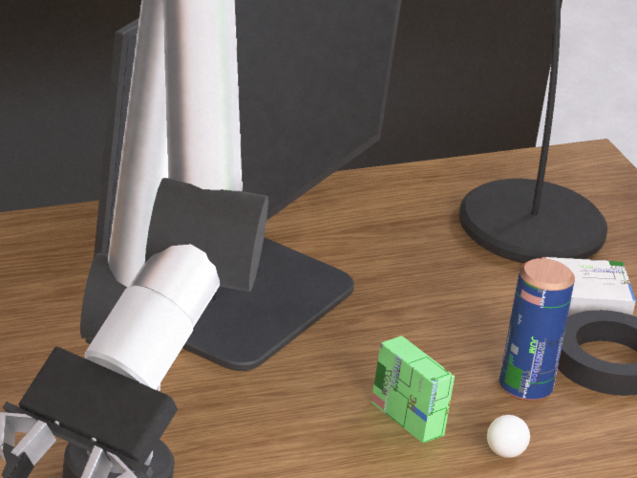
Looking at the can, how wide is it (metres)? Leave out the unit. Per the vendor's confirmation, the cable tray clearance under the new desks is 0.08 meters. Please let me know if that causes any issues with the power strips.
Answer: 0.05
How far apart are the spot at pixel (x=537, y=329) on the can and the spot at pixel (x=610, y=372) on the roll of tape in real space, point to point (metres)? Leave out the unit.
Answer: 0.11
